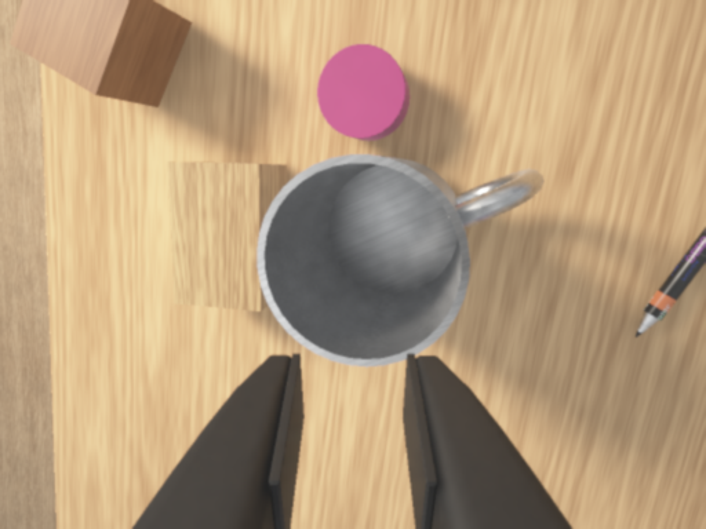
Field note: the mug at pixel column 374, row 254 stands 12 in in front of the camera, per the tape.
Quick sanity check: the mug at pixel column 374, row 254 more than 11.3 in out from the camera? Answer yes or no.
Yes
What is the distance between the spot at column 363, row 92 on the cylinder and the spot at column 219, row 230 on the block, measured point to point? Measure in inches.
4.4 in
